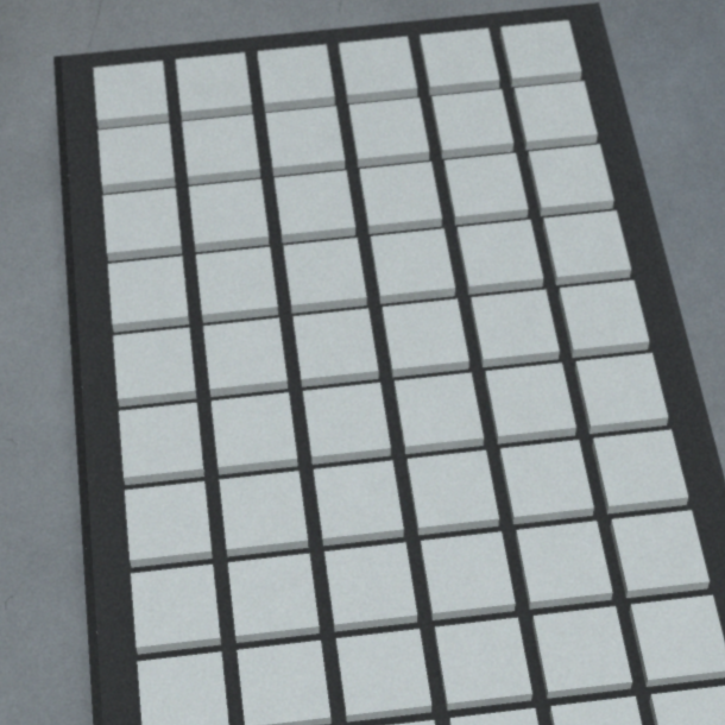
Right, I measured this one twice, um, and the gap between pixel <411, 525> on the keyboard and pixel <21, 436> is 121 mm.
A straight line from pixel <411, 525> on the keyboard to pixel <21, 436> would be 121 mm long.
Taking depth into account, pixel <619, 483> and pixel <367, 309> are 90 mm apart.
